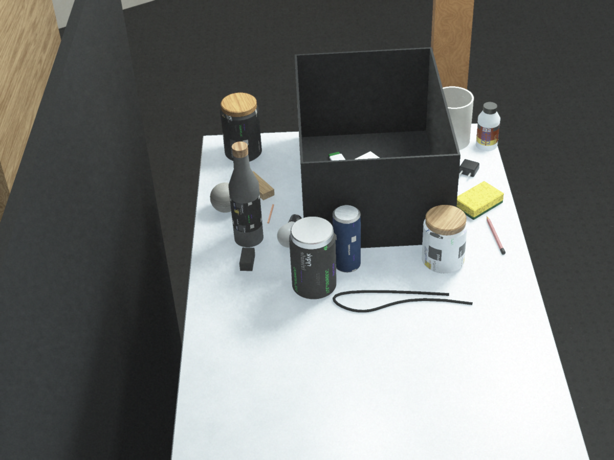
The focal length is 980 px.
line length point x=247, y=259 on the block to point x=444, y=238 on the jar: 0.39 meters
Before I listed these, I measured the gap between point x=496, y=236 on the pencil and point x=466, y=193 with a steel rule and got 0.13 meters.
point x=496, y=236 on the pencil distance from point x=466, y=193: 0.13 meters
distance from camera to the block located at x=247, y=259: 1.98 meters
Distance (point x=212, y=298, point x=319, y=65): 0.62 meters
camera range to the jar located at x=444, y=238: 1.9 meters
